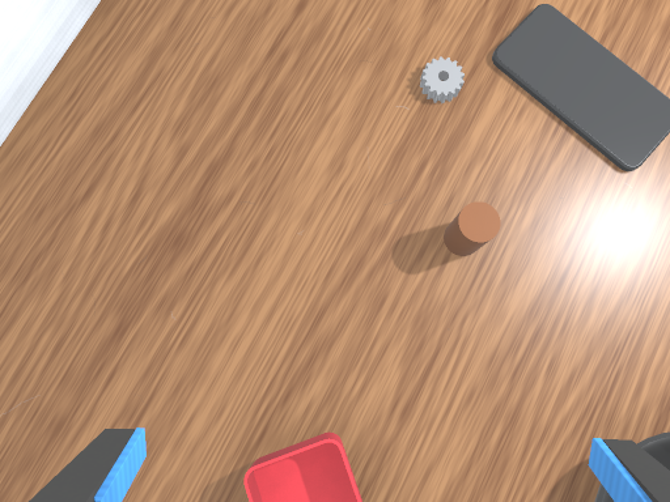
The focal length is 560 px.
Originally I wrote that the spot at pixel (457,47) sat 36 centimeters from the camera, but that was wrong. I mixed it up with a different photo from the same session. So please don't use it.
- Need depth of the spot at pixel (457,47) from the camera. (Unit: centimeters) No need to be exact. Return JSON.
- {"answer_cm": 44}
